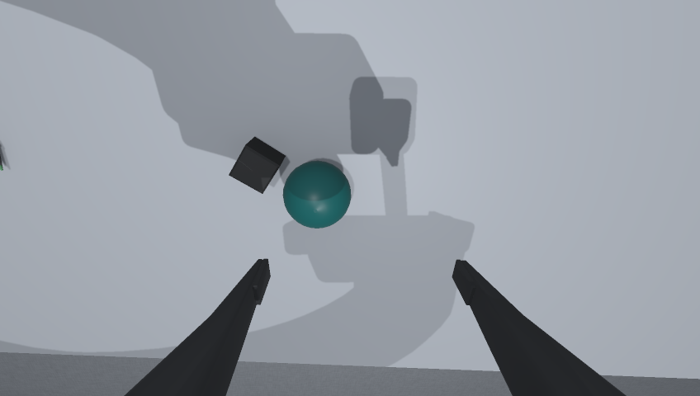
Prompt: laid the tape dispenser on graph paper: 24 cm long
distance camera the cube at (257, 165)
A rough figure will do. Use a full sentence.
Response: The scene depth at the cube at (257, 165) is 17 cm.

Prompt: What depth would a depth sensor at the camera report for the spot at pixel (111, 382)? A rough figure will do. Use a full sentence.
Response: Measured from the camera, the spot at pixel (111, 382) is 169 cm away.

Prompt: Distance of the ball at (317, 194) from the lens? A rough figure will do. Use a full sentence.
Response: The scene depth at the ball at (317, 194) is 16 cm.

